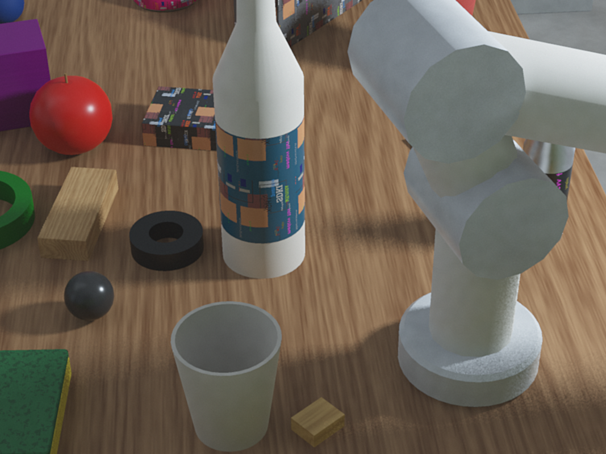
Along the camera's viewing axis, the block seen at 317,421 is 95.5 cm out.
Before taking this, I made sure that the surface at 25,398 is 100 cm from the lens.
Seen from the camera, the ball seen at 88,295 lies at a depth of 108.9 cm.
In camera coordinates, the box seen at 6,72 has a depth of 133.3 cm.
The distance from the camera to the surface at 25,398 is 100 cm.
